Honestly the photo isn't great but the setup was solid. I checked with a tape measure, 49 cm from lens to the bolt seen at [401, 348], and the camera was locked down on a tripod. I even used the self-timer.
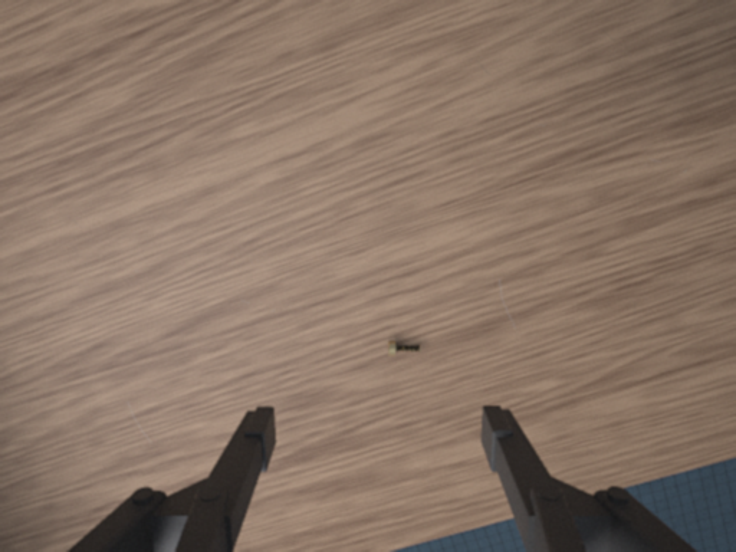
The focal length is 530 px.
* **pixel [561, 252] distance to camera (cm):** 47
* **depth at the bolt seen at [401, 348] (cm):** 49
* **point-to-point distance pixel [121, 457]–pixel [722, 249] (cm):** 60.8
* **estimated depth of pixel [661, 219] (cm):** 45.9
